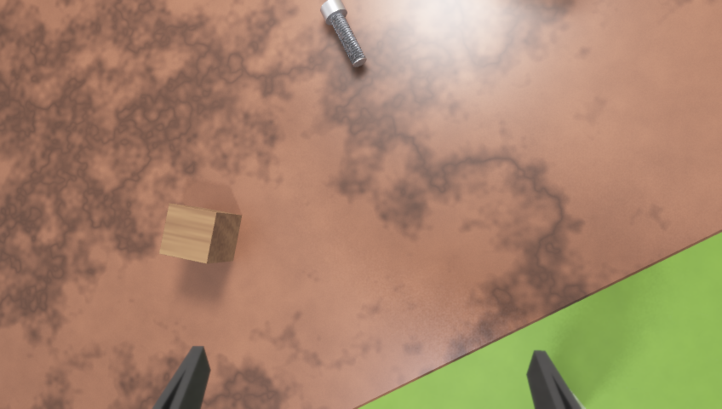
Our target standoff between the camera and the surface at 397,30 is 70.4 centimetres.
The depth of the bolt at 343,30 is 37.8 centimetres.
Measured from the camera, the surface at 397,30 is 38.5 centimetres away.
